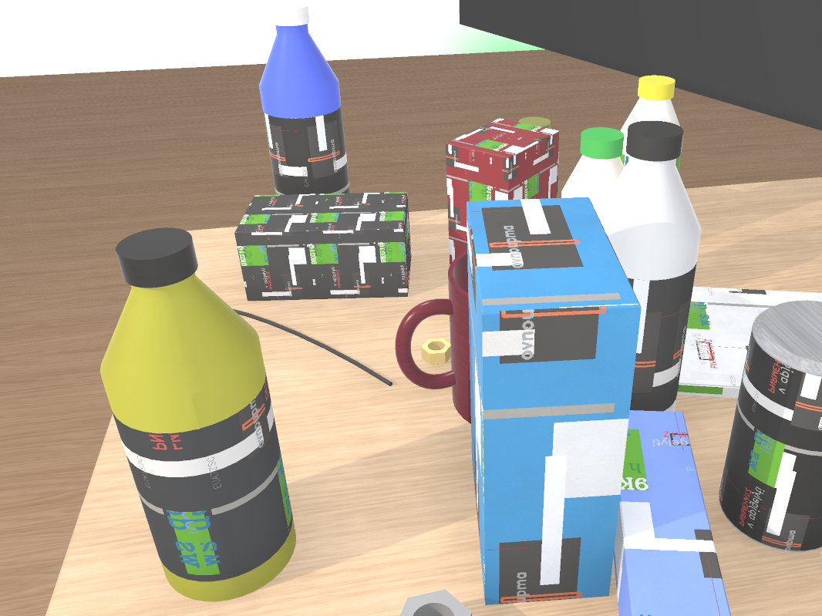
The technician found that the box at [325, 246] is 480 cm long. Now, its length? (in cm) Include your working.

480 cm can't be right, so I'll go by the picture.
Depth ≈ 62.3 cm
Edges: (237, 248), (410, 243)
Size in pixels = √((410 − 237)² + (248 − 243)²) = 173 px
Focal length ≈ 780 px
Real size = depth × size in pixels / focal length = 62.3 × 173 / 780 = 13.8 cm
